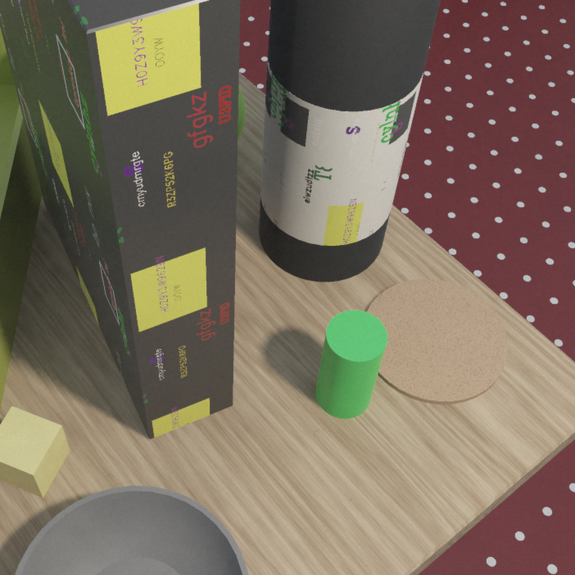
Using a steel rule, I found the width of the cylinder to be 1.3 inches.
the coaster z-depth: 22.5 inches.
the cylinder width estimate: 1.3 inches.
